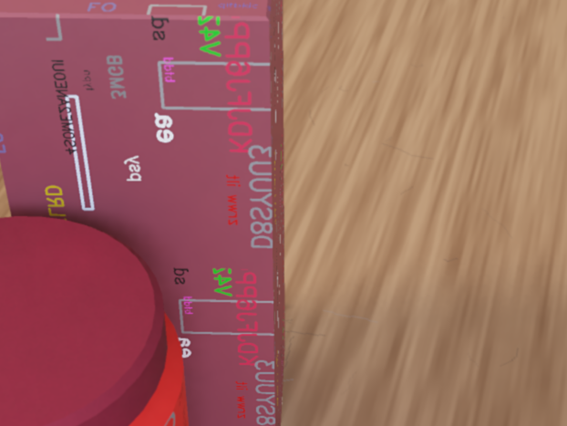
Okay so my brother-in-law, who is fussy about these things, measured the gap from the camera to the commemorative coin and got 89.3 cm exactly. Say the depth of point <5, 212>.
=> ~50 cm
